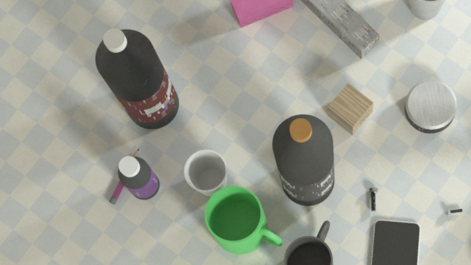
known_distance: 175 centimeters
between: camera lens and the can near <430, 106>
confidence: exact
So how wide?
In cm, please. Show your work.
Depth ≈ 175.0 cm, as given
Edges: (406, 98), (454, 114)
Apparent size = √((454 - 406)² + (114 - 98)²) = 51 px
Focal length ≈ 1060 px
Physical size = depth × apparent size / focal length = 175.0 × 51 / 1060 = 8.4 cm
